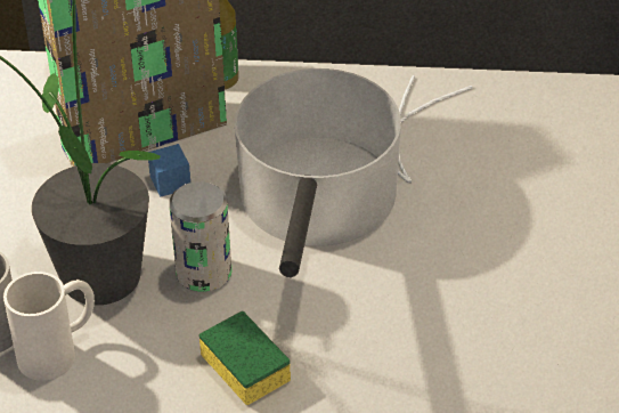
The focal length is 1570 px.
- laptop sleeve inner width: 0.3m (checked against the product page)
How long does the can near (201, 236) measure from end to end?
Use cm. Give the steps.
Depth ≈ 180.2 cm
Edges: (196, 181), (204, 291)
Span in pixels = √((204 - 196)² + (291 - 181)²) = 110 px
Physical span = depth × span in pixels / focal length = 180.2 × 110 / 1570 = 12.6 cm
